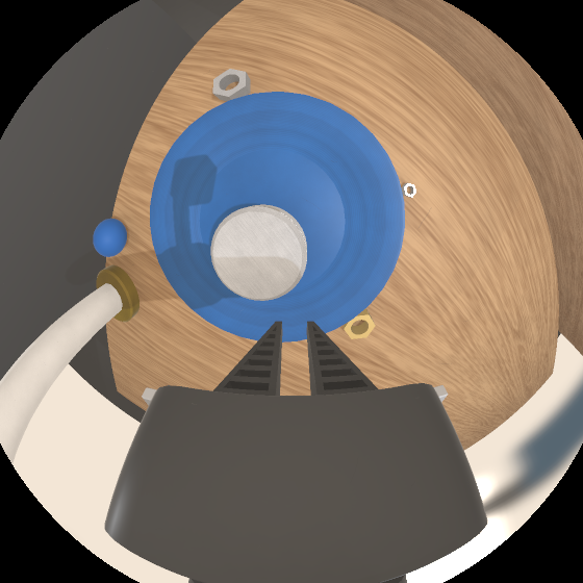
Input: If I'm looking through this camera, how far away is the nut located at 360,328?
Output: around 23 cm
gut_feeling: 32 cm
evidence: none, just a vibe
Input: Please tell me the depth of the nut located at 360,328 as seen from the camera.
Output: around 23 cm
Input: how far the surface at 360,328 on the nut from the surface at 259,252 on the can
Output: around 14.7 cm
